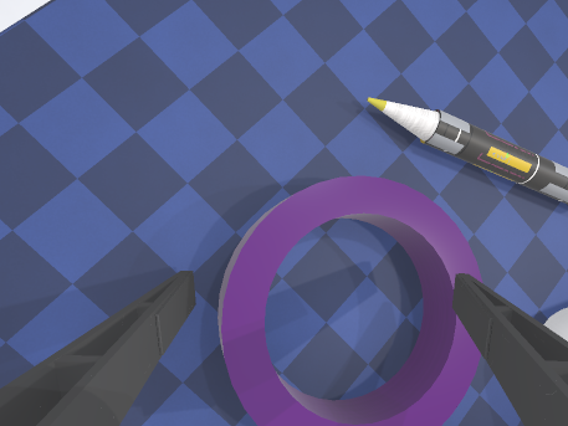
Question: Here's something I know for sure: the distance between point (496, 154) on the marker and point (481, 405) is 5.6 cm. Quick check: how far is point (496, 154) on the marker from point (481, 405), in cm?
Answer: The stated value is 5.6 centimeters.

